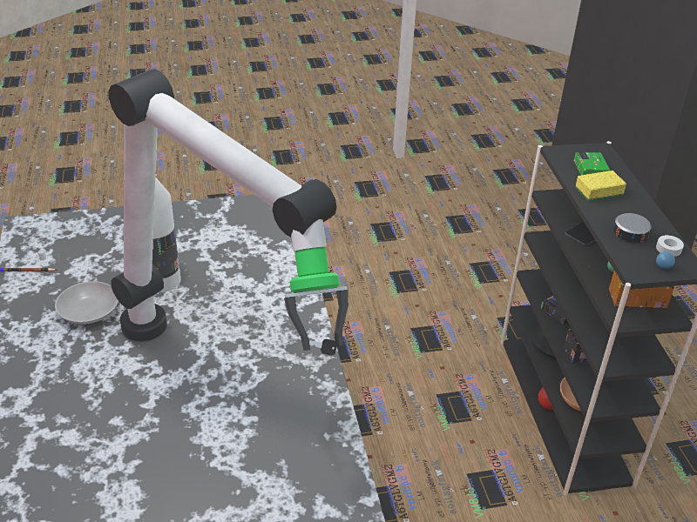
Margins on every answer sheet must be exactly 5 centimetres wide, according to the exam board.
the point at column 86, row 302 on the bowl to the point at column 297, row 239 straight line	73 centimetres.
